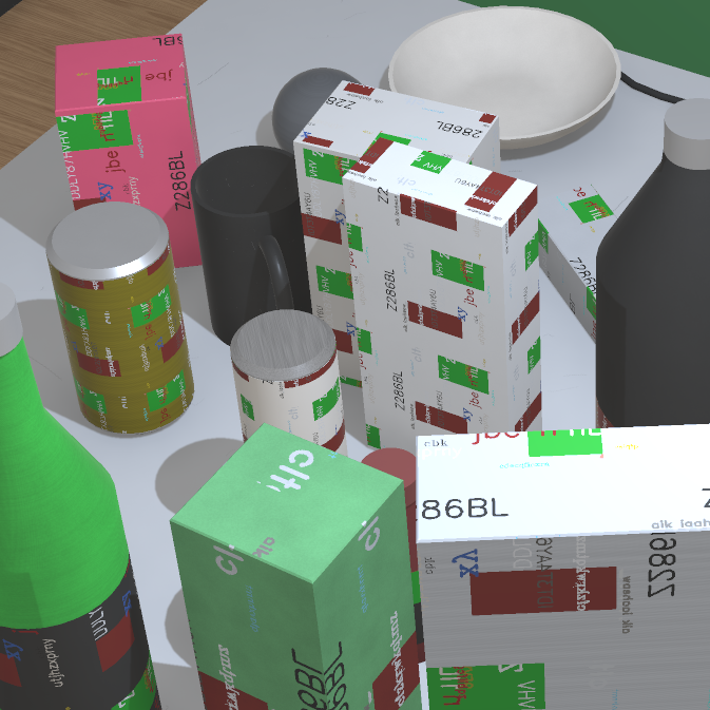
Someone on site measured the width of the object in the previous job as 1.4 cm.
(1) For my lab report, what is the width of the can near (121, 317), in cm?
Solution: Roughly 6.5 cm
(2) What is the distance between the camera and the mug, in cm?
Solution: Roughly 124.2 cm
